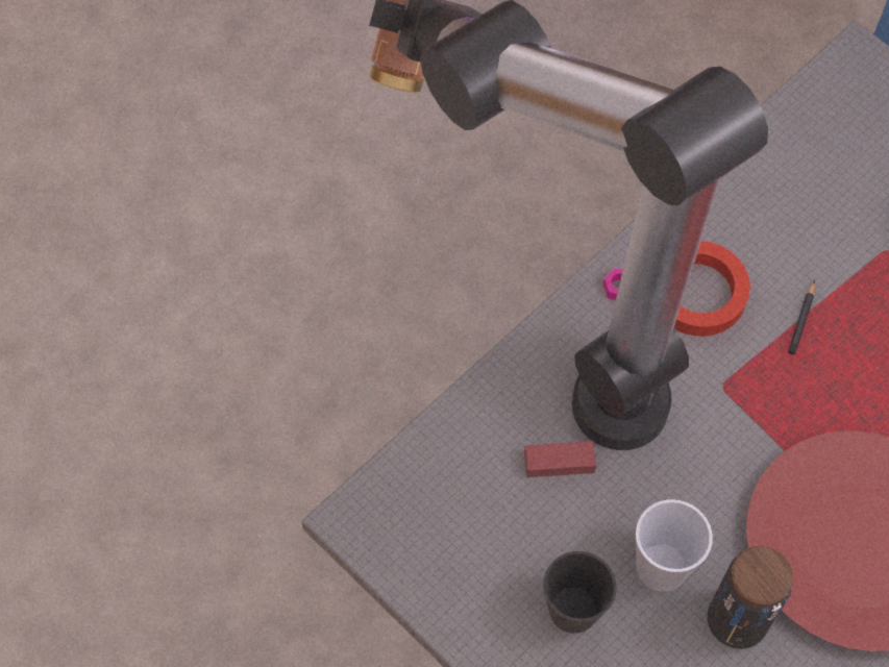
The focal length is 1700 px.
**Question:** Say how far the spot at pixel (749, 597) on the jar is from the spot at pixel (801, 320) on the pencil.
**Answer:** 0.41 meters

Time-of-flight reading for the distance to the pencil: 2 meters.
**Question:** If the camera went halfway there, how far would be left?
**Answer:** 1 meter

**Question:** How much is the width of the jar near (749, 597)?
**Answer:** 0.06 meters

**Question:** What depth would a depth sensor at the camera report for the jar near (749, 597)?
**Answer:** 1.7 meters

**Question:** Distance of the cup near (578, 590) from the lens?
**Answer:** 1.85 meters

